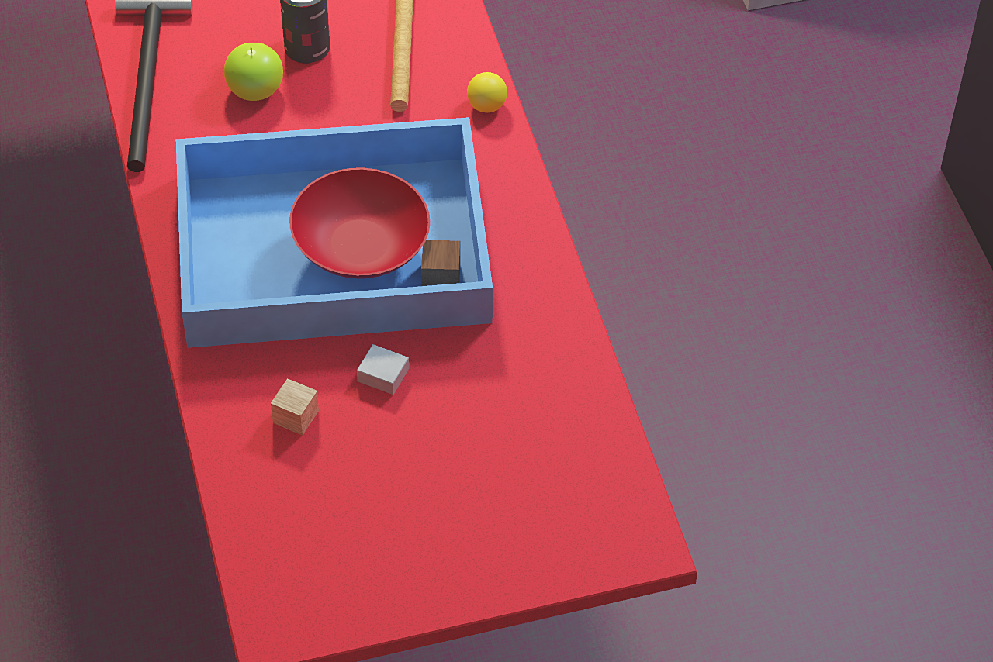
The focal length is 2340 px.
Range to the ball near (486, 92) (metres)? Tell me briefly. Looks like 3.27m.
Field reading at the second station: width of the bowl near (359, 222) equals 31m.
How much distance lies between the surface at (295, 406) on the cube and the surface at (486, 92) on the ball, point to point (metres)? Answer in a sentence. It's about 0.59m.
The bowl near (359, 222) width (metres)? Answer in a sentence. 31m can't be right. It looks like about 0.19m.
